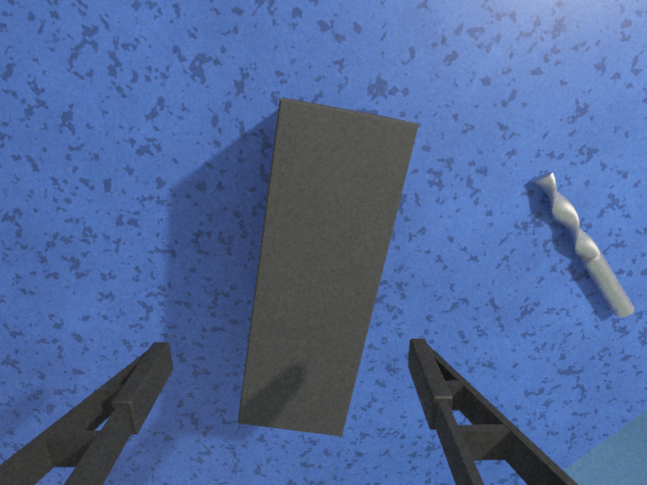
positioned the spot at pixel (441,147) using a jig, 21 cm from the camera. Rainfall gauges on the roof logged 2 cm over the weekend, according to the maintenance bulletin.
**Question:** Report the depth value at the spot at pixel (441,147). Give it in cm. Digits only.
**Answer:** 21

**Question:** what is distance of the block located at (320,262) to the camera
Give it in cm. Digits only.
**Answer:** 15.9

